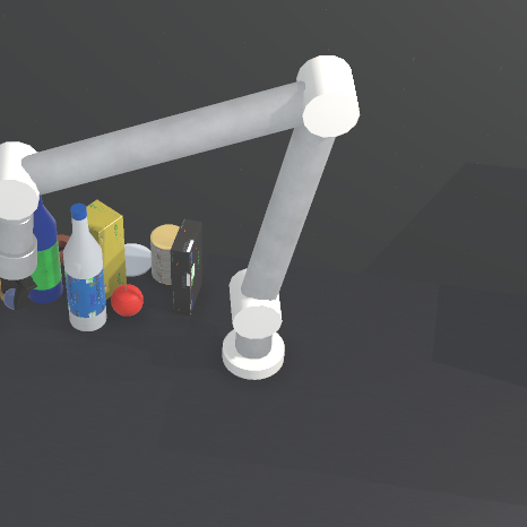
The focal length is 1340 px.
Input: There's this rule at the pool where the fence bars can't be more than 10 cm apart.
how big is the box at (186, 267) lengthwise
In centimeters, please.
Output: 20 cm
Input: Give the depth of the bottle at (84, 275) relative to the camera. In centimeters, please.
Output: 259 cm
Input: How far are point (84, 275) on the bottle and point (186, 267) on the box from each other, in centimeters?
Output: 20 cm
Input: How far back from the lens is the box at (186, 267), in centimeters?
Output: 263 cm
